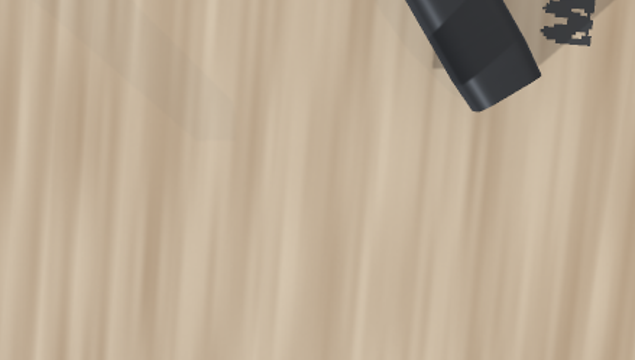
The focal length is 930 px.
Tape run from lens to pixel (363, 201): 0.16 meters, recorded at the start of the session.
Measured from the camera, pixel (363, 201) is 0.16 meters away.
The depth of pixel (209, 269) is 0.16 meters.
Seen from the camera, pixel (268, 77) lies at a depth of 0.16 meters.
